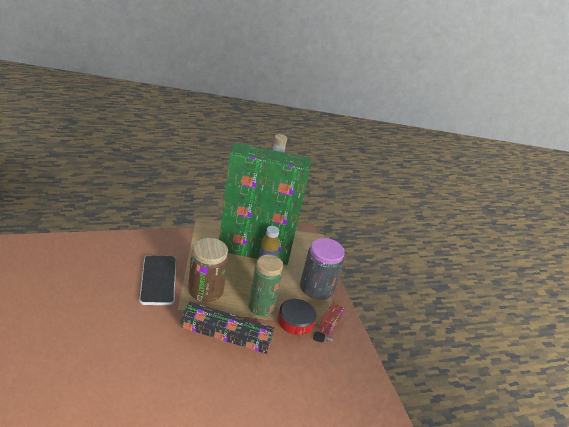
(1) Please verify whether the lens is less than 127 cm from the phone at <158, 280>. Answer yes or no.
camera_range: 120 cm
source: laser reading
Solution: yes
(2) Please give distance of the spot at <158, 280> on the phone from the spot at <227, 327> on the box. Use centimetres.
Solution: Straight line: 22 cm.
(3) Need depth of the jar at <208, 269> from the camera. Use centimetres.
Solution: That's 112 cm.
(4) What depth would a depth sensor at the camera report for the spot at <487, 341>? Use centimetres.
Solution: It's 207 cm away.
